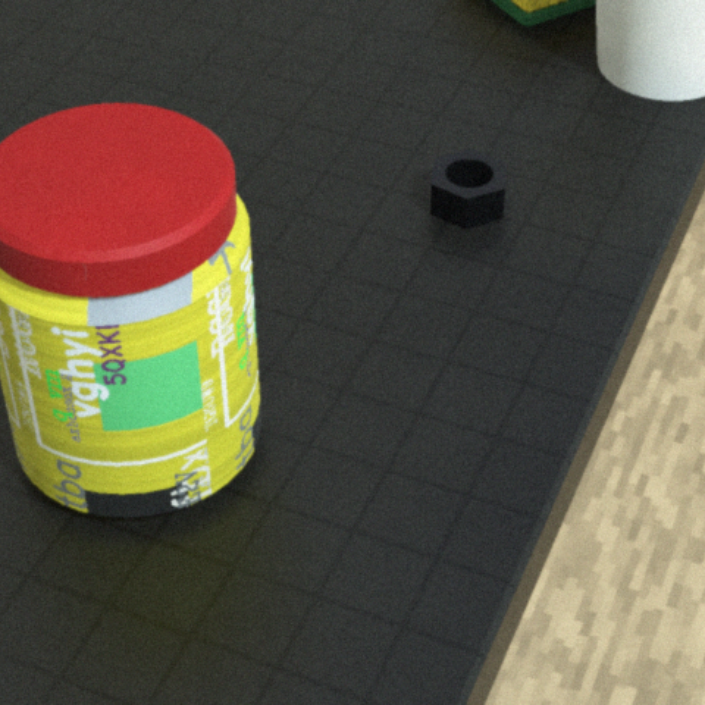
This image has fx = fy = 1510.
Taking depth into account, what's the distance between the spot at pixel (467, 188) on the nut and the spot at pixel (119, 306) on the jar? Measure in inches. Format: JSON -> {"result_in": 7.2}
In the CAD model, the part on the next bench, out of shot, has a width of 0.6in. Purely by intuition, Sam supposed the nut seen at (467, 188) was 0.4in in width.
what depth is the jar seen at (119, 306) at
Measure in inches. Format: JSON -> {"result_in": 14.8}
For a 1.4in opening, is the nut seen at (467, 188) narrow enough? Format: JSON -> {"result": true}
